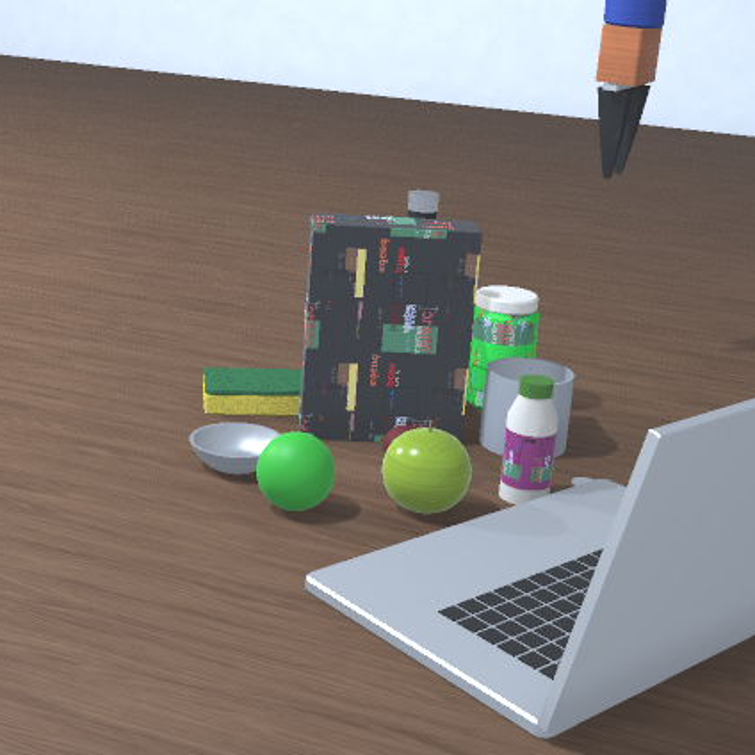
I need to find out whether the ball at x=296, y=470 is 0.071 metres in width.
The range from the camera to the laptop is 0.797 metres.
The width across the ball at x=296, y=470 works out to 0.064 metres.
